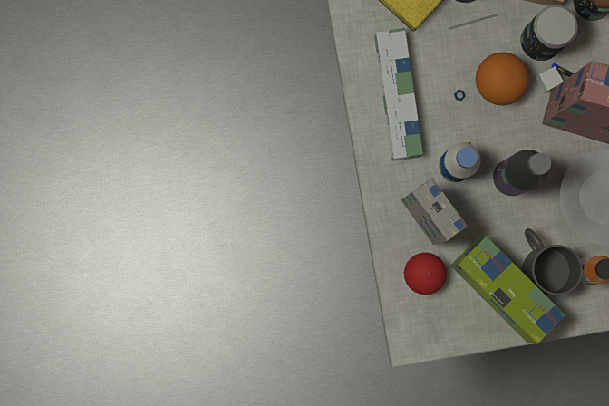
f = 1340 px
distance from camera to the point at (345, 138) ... 288 cm
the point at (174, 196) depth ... 286 cm
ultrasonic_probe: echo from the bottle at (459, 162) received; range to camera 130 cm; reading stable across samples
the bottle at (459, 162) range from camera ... 130 cm
